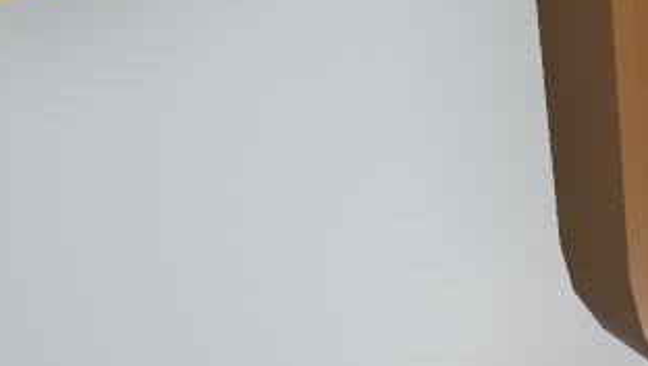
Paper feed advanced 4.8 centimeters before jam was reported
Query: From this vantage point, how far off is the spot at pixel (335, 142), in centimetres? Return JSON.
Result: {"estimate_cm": 15.1}
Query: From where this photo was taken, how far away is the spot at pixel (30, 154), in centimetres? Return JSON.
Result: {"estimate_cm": 14}
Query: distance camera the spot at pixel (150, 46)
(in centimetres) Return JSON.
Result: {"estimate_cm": 13.9}
